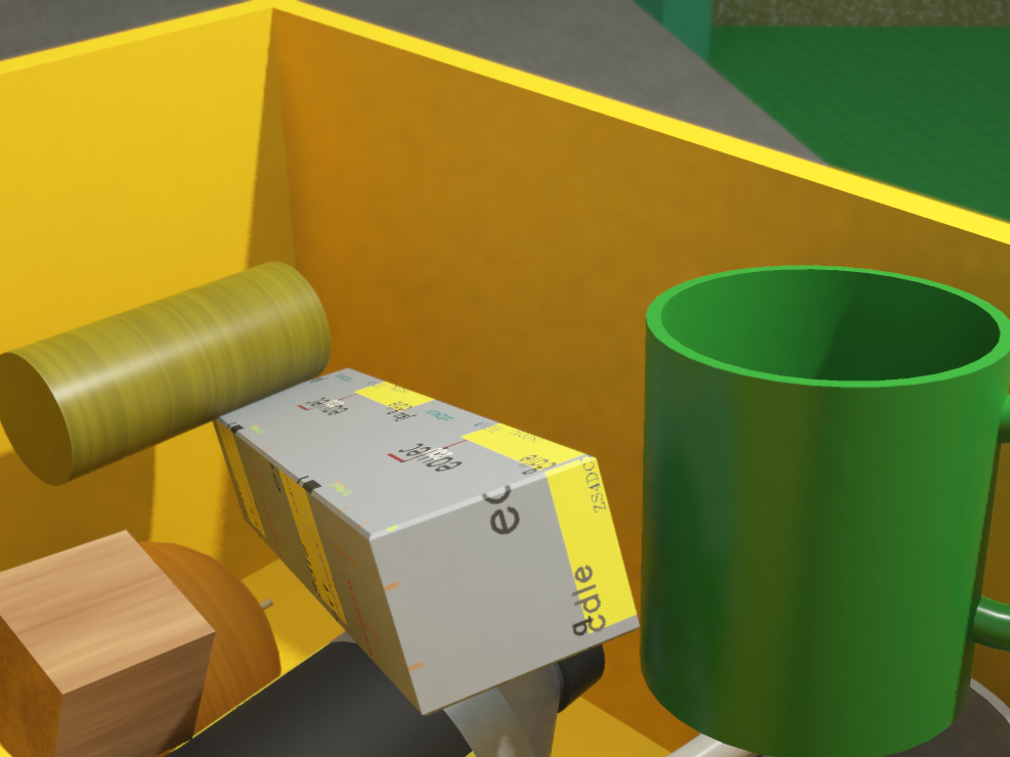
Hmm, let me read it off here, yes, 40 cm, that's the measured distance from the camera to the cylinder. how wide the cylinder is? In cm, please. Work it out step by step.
Distance: about 40.0 cm (given)
Edges: (141, 306), (185, 432)
Apparent size = sqrt((185 - 141)^2 + (432 - 306)^2) = 133 px
Focal length: about 1430 px
True size = distance * apparent size / focal length = 40.0 * 133 / 1430 = 3.7 cm
